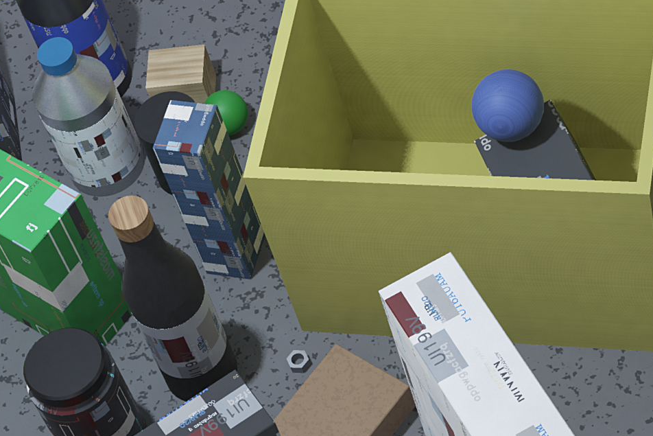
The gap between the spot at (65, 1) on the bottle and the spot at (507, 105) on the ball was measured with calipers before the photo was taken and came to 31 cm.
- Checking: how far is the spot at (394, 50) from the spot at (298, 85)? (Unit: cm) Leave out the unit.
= 8
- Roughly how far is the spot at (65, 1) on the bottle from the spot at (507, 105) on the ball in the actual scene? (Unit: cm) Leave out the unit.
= 31
